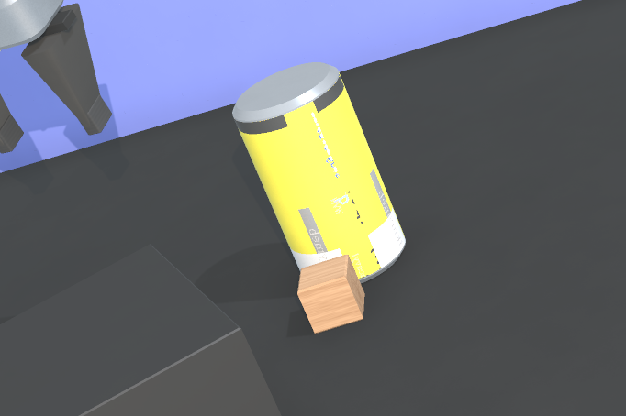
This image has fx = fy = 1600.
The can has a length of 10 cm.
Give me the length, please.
10 cm
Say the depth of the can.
68.4 cm
